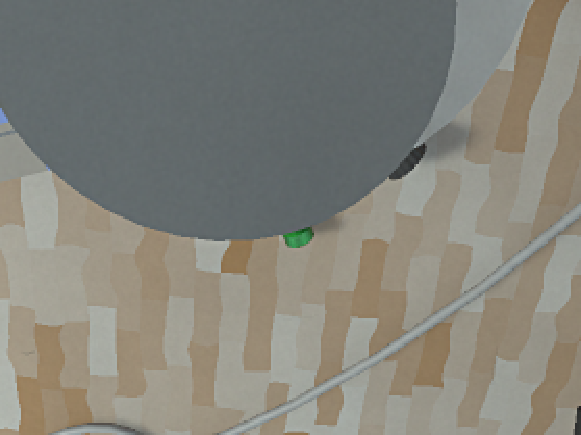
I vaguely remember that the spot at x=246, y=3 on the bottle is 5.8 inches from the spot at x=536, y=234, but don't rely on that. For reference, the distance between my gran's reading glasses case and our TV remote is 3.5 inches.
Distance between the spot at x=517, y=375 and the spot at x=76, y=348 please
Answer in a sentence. They're about 6.1 inches apart.
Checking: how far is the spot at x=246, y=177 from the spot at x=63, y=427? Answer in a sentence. It's about 9.9 inches.
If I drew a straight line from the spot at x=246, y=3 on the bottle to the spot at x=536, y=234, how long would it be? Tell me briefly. roughly 7.9 inches
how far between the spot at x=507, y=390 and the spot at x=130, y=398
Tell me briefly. Roughly 5.3 inches in a straight line.
